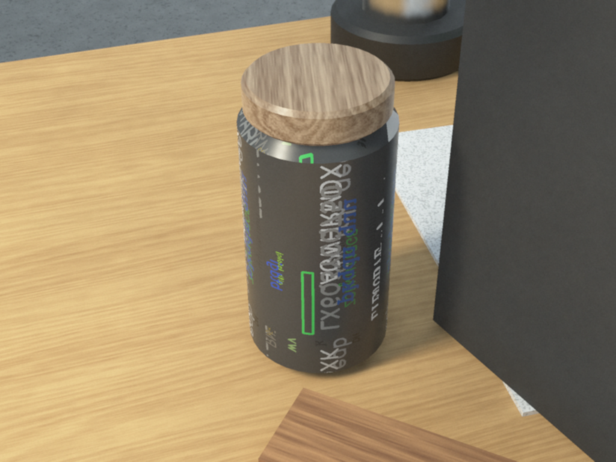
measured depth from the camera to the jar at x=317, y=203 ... 360mm.
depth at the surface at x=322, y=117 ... 340mm.
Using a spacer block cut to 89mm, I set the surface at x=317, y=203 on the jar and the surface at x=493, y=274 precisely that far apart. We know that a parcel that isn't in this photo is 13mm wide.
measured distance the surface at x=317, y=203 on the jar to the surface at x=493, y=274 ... 89mm.
